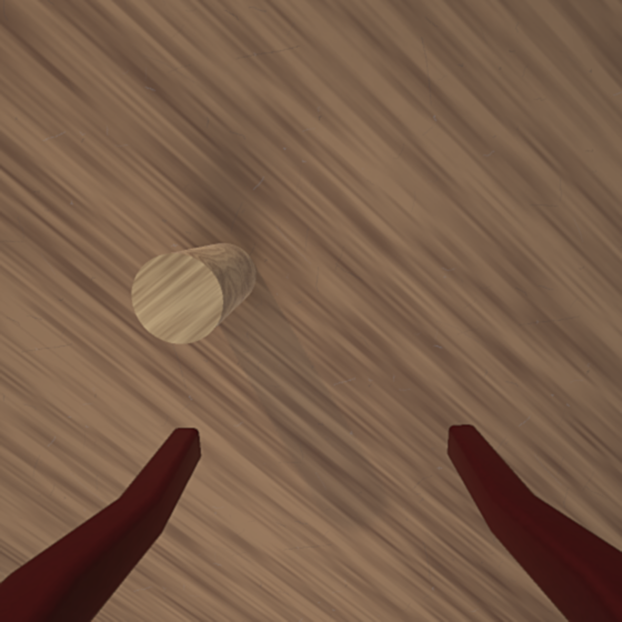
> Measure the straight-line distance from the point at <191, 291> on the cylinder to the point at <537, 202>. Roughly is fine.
Approximately 0.16 m
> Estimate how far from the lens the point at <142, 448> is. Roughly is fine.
Approximately 0.22 m
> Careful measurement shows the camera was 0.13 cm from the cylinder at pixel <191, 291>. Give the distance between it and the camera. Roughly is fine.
About 0.13 m, going by the photo. Is 0.13 cm a typo?
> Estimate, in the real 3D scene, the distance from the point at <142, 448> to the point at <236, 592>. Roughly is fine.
Approximately 0.11 m
